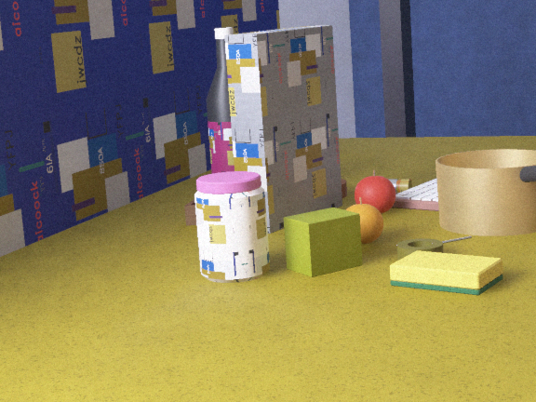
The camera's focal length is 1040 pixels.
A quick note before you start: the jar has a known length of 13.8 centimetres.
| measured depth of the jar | 126.8 centimetres. |
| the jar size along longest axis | 13.8 centimetres. |
